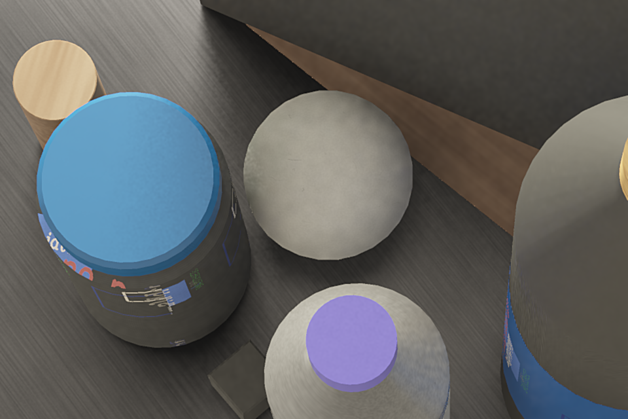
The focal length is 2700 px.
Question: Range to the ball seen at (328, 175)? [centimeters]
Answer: around 103.1 centimeters

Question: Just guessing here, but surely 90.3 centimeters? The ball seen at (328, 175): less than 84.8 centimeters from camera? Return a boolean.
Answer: false

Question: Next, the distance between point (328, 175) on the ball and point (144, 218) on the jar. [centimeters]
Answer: around 9.6 centimeters

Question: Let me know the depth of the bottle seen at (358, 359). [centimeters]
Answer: around 88.6 centimeters

